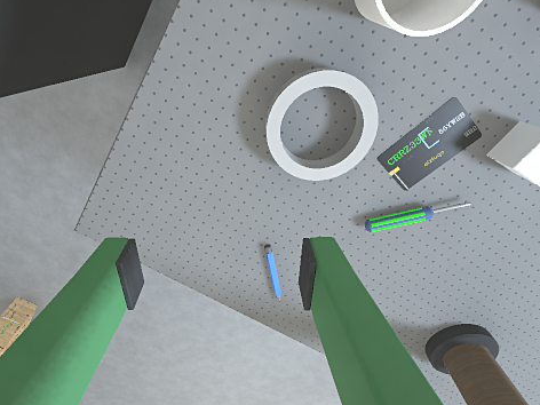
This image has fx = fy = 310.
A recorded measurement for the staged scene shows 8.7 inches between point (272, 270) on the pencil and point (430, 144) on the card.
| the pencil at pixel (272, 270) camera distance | 15.5 inches |
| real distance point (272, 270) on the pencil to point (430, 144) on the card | 8.7 inches |
